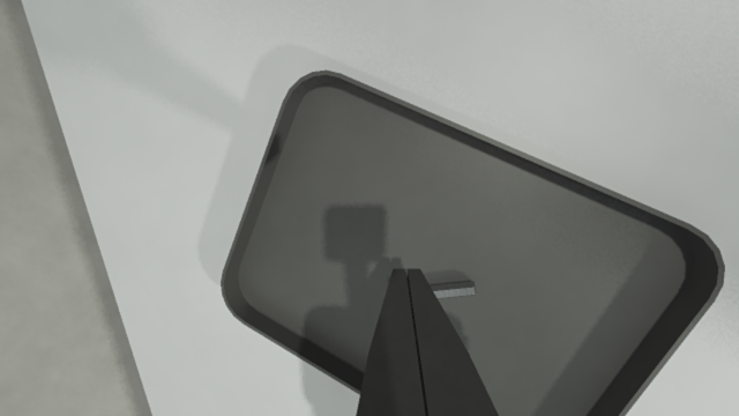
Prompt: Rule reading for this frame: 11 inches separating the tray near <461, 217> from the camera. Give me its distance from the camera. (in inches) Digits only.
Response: 11

